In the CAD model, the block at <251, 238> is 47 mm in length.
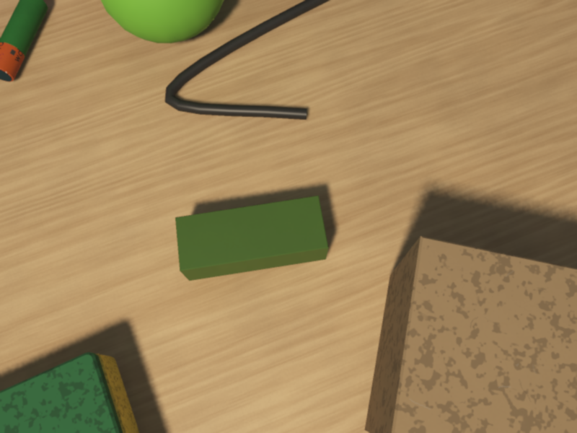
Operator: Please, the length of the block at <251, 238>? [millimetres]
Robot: 47 mm.
